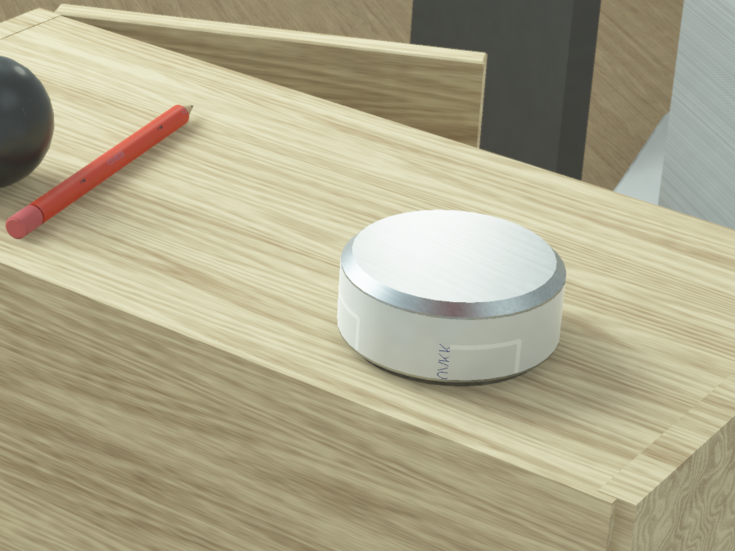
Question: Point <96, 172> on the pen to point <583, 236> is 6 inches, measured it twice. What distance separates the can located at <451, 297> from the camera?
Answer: That's 23 inches.

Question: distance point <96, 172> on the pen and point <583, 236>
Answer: I get 6 inches.

